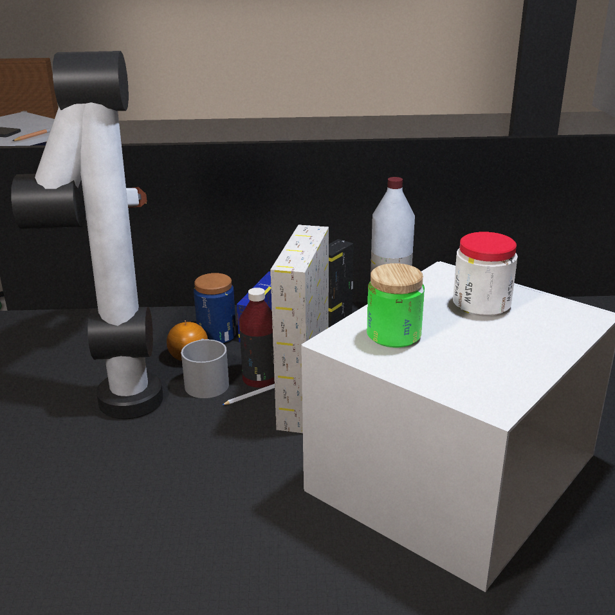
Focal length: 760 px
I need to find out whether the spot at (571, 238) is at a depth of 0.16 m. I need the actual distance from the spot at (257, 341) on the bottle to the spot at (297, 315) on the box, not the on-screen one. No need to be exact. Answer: 0.21 m
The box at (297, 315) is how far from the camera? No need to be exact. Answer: 1.2 m
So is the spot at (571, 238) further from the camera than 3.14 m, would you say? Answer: no
